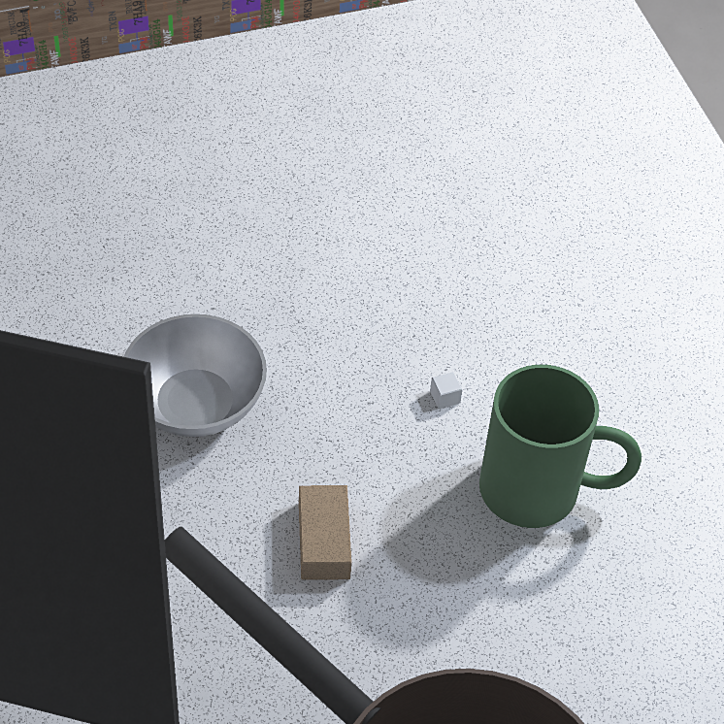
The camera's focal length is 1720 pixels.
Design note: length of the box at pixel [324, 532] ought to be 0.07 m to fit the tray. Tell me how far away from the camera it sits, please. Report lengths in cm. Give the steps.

True size ~ 7.0 cm
Edges: (323, 486), (326, 579)
Size in the image = sqrt((326 - 323)**2 + (579 - 486)**2) = 93 px
Depth = focal length * true size / size in the image = 1720 * 7.0 / 93 = 129.5 cm
